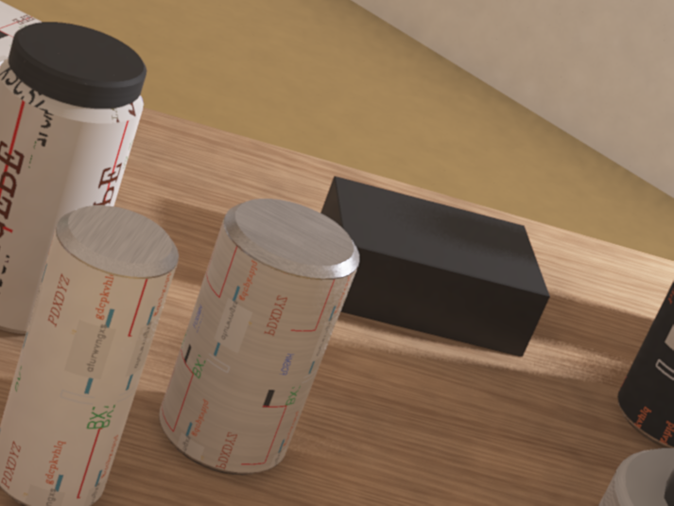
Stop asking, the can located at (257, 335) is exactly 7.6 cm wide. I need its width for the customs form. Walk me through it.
Physical size = 7.6 cm (as stated)
So the width is 7.6 cm.
